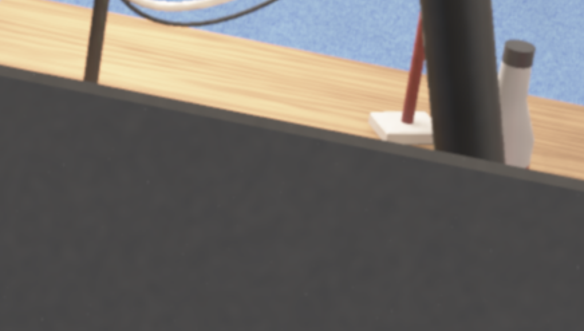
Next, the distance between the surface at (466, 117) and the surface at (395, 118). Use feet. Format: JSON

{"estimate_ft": 2.4}

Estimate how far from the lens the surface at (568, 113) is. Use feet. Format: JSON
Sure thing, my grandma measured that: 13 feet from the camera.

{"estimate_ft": 13}

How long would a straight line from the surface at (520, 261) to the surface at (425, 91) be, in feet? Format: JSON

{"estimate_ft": 4.5}

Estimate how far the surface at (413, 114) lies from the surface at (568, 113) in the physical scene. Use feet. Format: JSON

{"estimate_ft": 0.7}

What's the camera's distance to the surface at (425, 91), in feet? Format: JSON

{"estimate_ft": 13}

